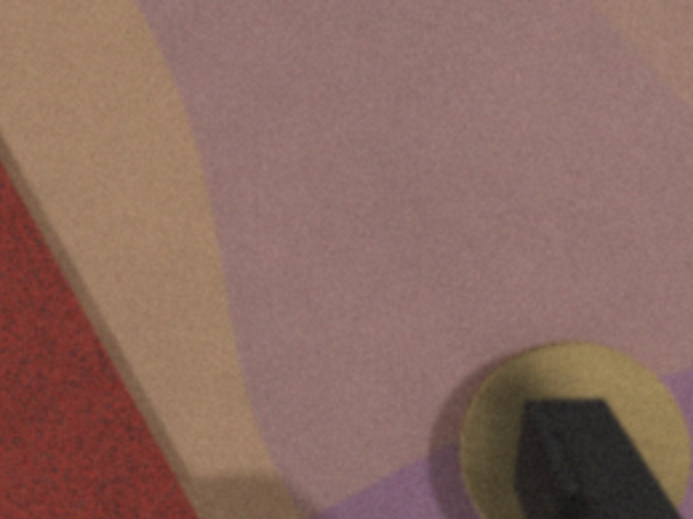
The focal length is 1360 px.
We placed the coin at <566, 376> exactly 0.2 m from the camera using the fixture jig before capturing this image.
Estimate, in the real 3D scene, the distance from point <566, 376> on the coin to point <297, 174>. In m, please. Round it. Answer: 0.05
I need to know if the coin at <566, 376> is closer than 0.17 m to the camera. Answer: No.
